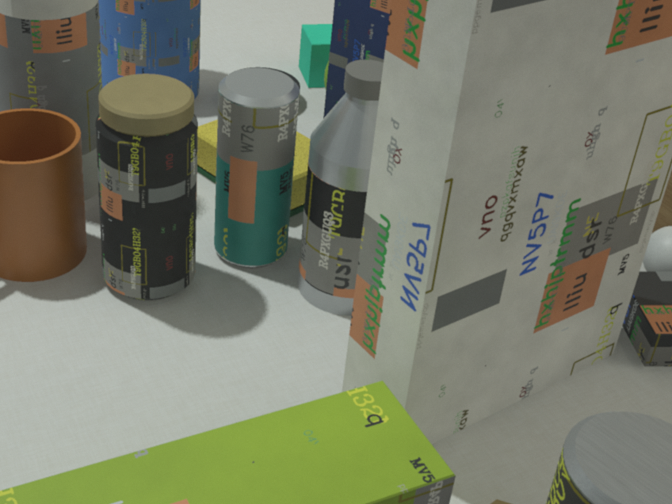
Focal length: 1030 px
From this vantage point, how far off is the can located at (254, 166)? 67.4 centimetres.
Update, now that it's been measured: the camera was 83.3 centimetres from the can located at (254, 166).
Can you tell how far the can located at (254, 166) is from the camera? 83.3 centimetres.
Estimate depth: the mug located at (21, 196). 80.5 centimetres.
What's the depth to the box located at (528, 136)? 62.1 centimetres.
